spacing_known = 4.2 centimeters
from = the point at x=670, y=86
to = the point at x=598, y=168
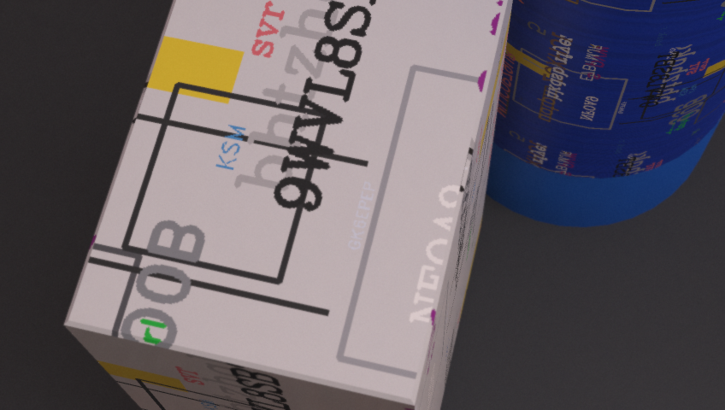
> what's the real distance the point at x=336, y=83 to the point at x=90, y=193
16 centimeters
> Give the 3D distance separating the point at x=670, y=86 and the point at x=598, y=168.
4.2 centimeters
